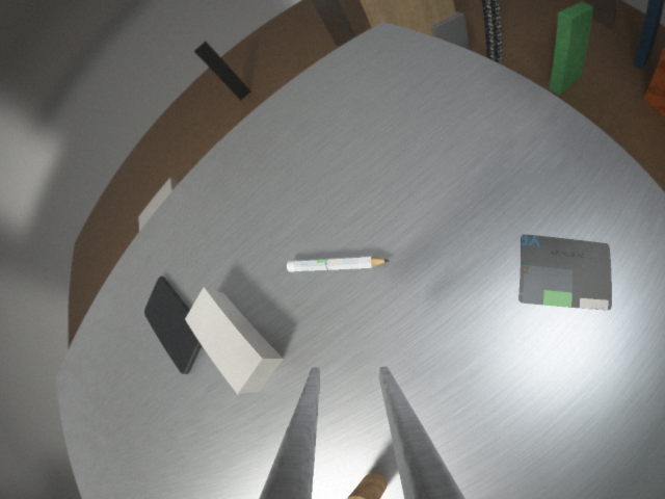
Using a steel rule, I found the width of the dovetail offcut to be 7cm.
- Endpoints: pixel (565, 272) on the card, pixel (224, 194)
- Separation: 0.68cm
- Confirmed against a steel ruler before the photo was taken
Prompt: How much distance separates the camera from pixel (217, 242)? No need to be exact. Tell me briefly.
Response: Pixel (217, 242) sits about 31cm away.

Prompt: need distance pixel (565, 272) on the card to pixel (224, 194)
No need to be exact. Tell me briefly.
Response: 0.68cm can't be right. It looks like about 38cm.

